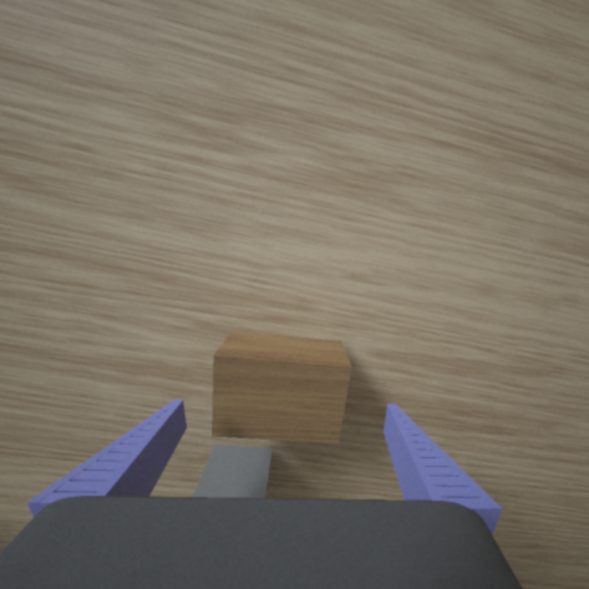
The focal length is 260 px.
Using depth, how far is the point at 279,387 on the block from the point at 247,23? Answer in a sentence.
The Euclidean distance from the point at 279,387 on the block to the point at 247,23 measures 18.4 centimeters.

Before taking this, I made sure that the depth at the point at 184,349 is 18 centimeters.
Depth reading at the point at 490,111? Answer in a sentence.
The camera sees the point at 490,111 at a depth of 14.2 centimeters.

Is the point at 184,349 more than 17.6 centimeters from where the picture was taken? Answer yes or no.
Yes.

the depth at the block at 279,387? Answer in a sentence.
The camera sees the block at 279,387 at a depth of 14.4 centimeters.

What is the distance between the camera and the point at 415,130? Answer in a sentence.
The depth at the point at 415,130 is 14.6 centimeters.

